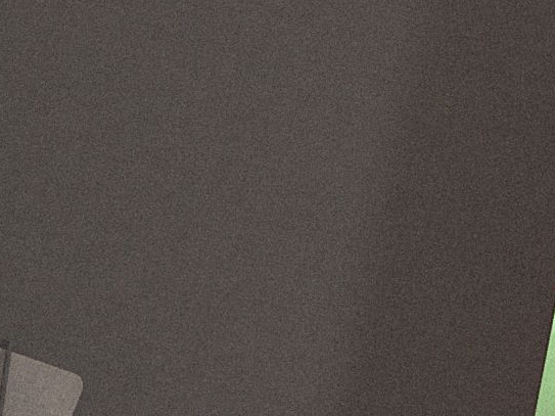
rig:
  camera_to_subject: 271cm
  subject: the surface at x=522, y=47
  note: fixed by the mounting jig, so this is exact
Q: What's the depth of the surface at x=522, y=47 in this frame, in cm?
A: 271cm
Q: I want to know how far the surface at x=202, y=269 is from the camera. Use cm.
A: 261cm
